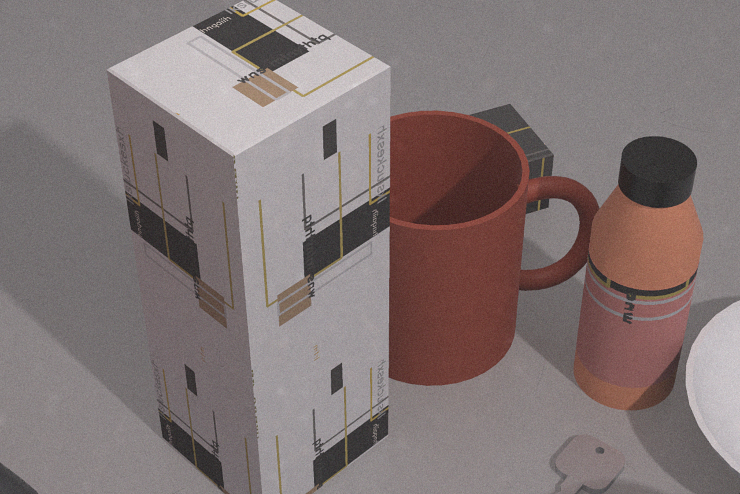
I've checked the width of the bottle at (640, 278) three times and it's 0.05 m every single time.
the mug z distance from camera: 0.68 m
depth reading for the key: 0.69 m
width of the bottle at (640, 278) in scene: 0.05 m
